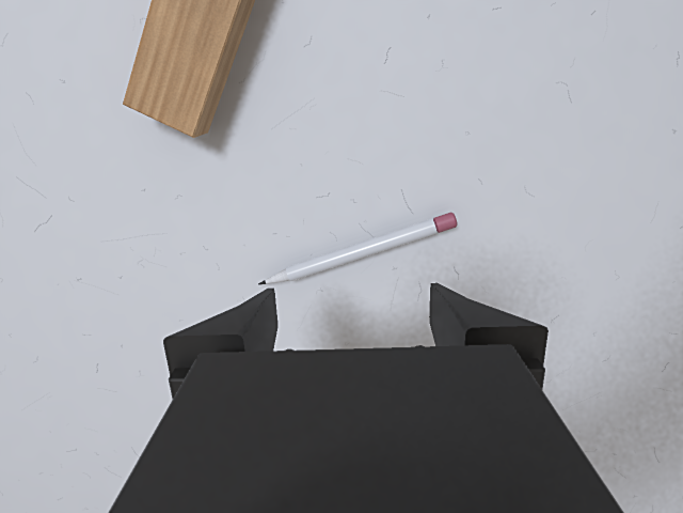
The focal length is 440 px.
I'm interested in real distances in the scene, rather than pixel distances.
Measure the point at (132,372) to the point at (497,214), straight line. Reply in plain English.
Looks like 0.238 metres.
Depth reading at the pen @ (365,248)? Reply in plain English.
The pen @ (365,248) sits about 0.234 metres away.
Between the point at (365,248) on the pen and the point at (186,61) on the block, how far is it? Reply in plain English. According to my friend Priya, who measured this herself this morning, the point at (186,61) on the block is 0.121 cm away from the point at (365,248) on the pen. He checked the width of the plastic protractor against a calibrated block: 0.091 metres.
I think there's been a mix-up: it looks like 0.121 metres, not 0.121 cm.
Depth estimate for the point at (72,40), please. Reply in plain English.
Its depth is about 0.206 metres.
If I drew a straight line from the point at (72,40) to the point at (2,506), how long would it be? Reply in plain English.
They're about 0.328 metres apart.
